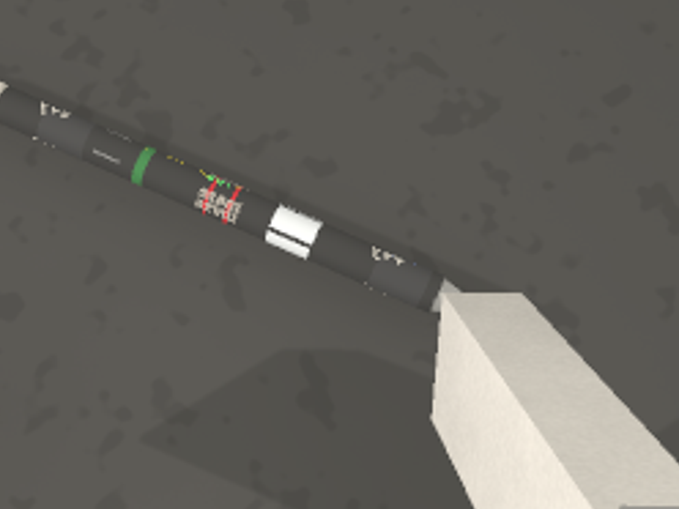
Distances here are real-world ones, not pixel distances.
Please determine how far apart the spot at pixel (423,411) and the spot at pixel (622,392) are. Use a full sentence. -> A string stretched from the spot at pixel (423,411) to the spot at pixel (622,392) would measure 0.039 metres.
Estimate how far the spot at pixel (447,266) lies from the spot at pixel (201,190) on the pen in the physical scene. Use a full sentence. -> Between the spot at pixel (201,190) on the pen and the spot at pixel (447,266), the distance is 0.052 metres.
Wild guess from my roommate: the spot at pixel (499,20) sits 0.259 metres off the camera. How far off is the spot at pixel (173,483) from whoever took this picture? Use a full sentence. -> The range from the camera to the spot at pixel (173,483) is 0.19 metres.
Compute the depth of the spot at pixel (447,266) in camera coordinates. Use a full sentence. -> Relative to the camera, the spot at pixel (447,266) sits at a depth of 0.214 metres.
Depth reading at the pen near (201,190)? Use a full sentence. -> The distance between the lens and the pen near (201,190) is 0.205 metres.
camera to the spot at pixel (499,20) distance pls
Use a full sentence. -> Relative to the camera, the spot at pixel (499,20) sits at a depth of 0.239 metres.
